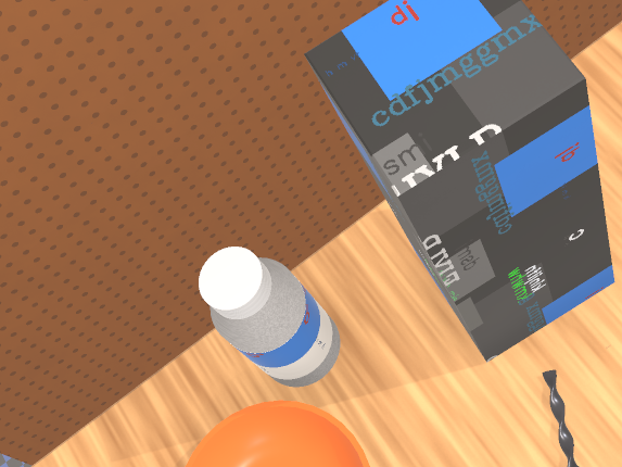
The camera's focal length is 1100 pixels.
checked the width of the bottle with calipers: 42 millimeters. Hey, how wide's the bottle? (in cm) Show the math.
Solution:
True span = 4.2 cm (given)
So the width is 4.2 cm.
